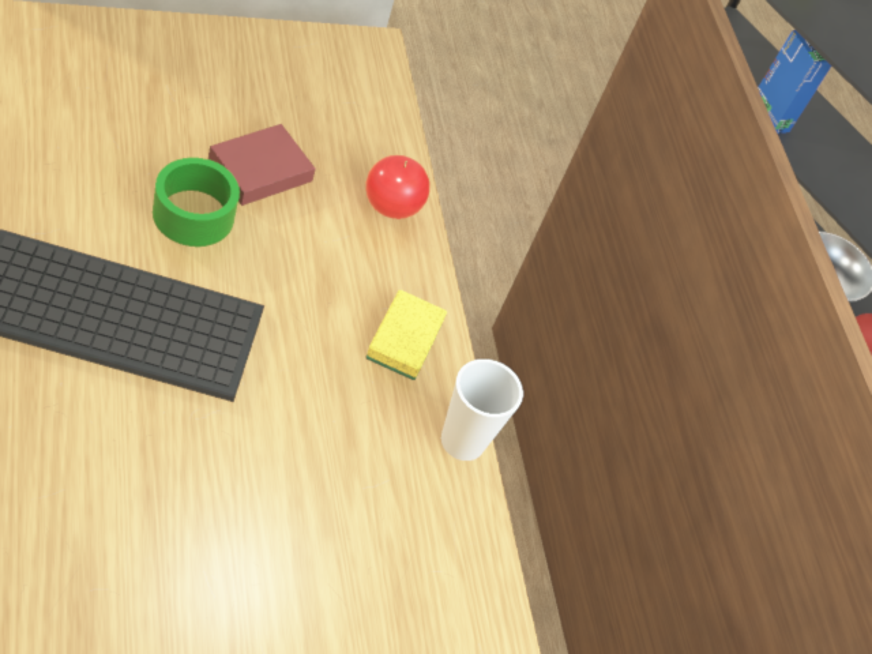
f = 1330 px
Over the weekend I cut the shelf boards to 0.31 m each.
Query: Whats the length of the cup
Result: About 0.11 m.
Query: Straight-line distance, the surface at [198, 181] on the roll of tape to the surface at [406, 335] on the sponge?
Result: 0.31 m
